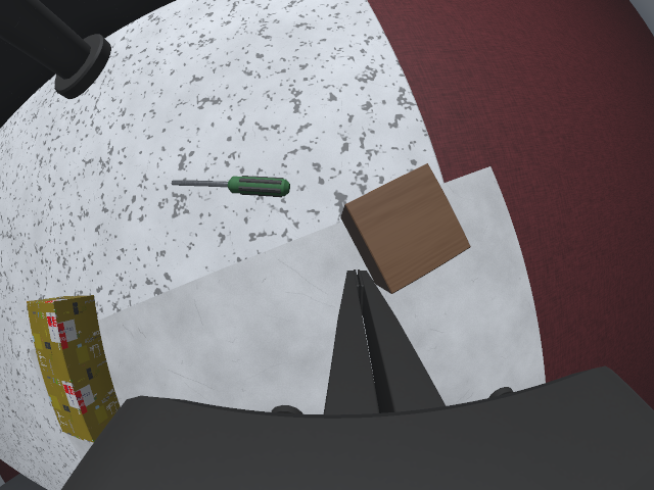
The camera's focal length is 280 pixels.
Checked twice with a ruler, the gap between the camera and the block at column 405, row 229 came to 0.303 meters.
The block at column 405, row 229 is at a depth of 0.303 meters.
